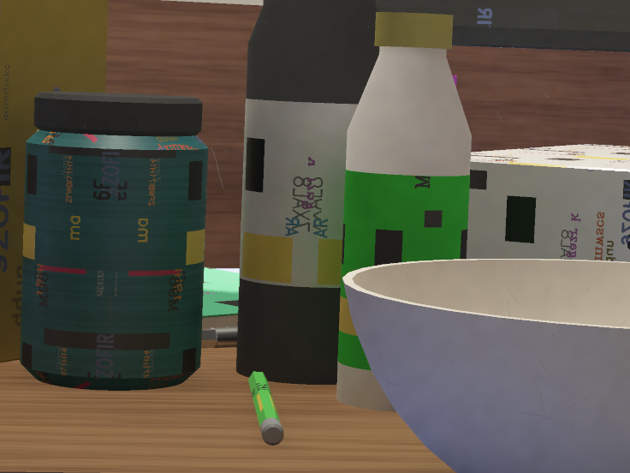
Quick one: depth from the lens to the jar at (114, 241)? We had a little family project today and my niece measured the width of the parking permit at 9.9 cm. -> 74.7 cm.
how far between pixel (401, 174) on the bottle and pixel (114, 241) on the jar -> 11.5 cm.
